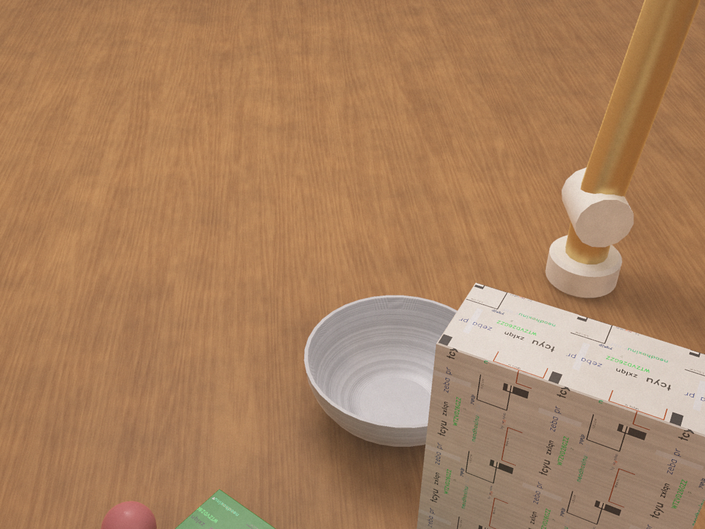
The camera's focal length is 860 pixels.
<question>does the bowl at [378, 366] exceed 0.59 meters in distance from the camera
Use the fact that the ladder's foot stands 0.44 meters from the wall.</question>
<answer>yep</answer>
